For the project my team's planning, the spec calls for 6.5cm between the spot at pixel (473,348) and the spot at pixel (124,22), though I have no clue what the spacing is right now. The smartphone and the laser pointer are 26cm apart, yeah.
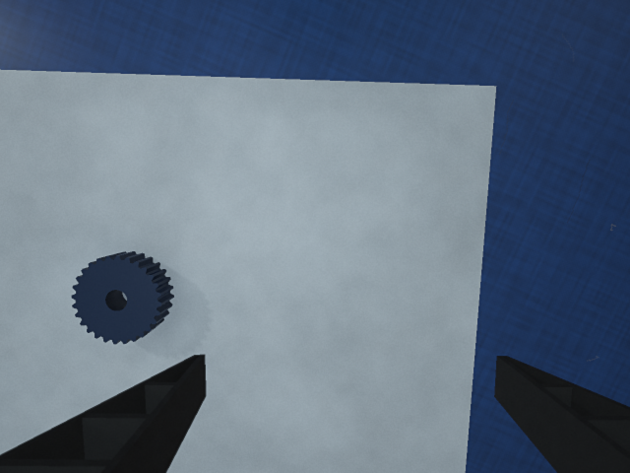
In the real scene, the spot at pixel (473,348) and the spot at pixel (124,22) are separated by 26.3cm, point to point.
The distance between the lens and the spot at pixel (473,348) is 20.4cm.
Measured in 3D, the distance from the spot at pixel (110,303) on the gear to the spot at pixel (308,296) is 10.7cm.
